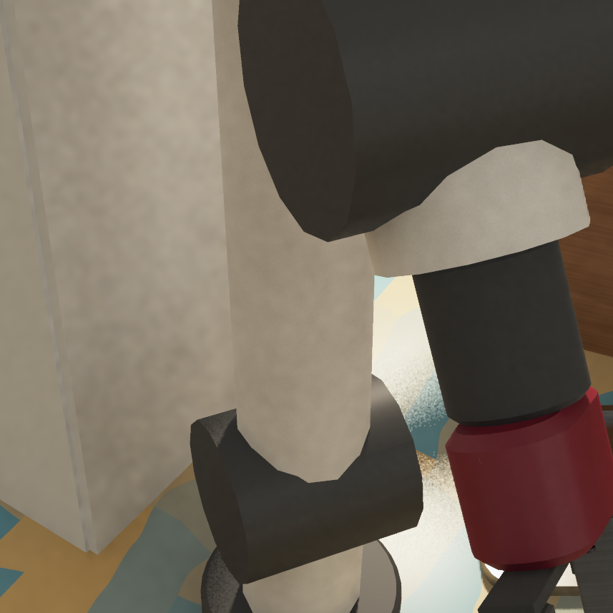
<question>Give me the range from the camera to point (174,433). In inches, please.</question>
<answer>37.6 inches</answer>
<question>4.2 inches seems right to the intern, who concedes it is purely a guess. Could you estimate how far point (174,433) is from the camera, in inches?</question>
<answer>37.6 inches</answer>
